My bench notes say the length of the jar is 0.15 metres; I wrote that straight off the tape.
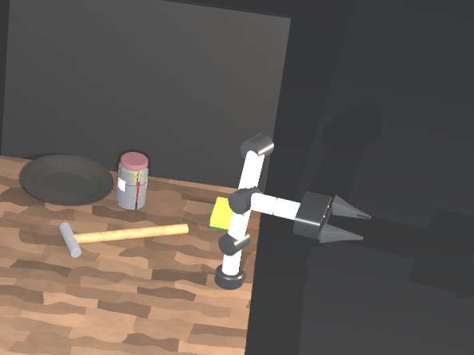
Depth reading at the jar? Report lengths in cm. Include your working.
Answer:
True size = 15.0 cm, as given
Opposite edges: (129, 209), (135, 152)
Size in the image = √((135 - 129)² + (209 - 152)²) = 57 px
Focal length ≈ 1870 px
Distance = focal length × true size / size in the image = 1870 × 15.0 / 57 = 492.1 cm
